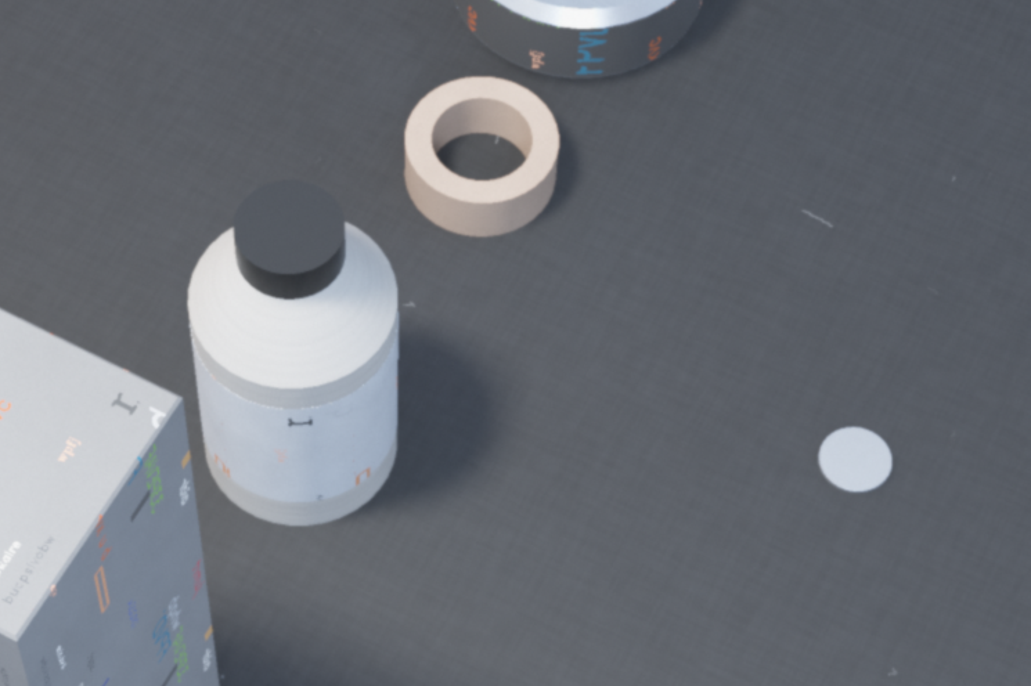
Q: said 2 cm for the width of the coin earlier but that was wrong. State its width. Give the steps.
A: Distance: about 85.2 cm
Endpoints: (818, 460), (890, 460)
Size in pixels = 890 - 818 = 72 px
Focal length: about 2840 px
True size = distance * size in pixels / focal length = 85.2 * 72 / 2840 = 2.2 cm
